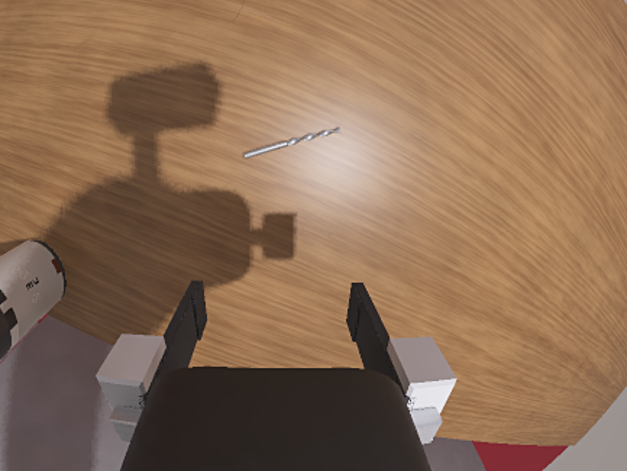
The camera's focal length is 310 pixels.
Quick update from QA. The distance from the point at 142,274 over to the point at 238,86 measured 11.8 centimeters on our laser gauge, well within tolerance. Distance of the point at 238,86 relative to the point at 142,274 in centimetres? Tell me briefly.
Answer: 11.8 centimeters
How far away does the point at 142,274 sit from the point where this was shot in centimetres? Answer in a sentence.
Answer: That's 16.4 centimeters.
